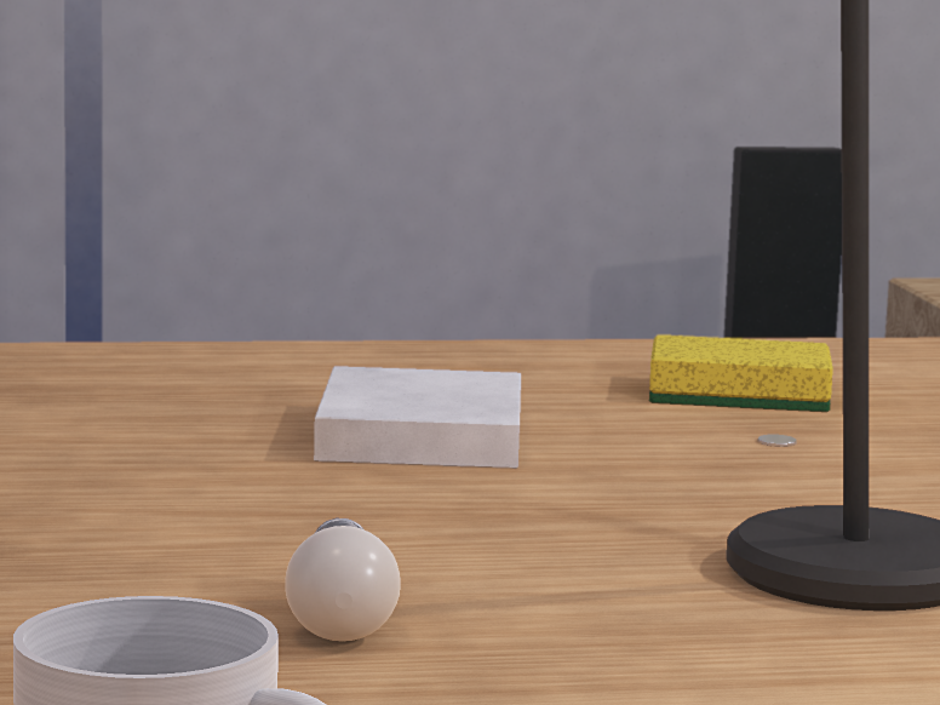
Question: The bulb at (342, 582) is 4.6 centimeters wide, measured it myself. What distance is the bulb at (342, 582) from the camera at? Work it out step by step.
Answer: Actual size ≈ 4.6 cm (as stated)
Opposite edges: (301, 624), (383, 542)
Apparent size = √((383 - 301)² + (624 - 542)²) = 116 px
Focal length ≈ 2550 px
Depth = focal length × actual size / apparent size = 2550 × 4.6 / 116 = 101.1 cm
